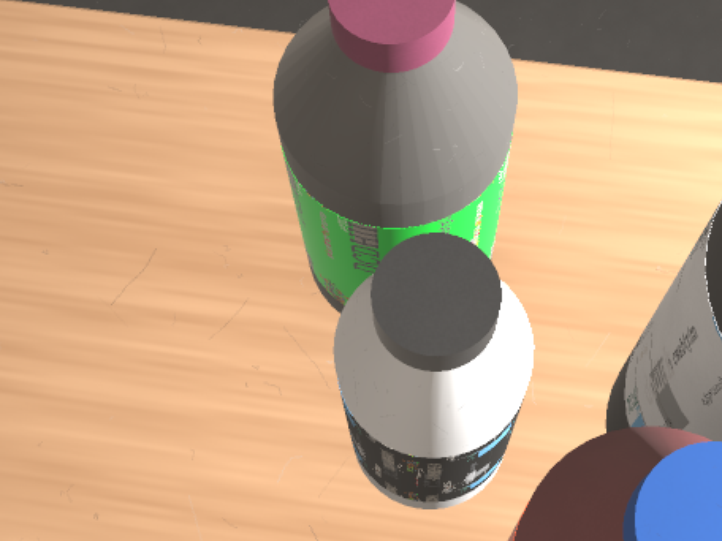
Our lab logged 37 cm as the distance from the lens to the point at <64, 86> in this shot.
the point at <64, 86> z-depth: 37 cm.
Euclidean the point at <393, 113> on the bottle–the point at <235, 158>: 12.7 cm.
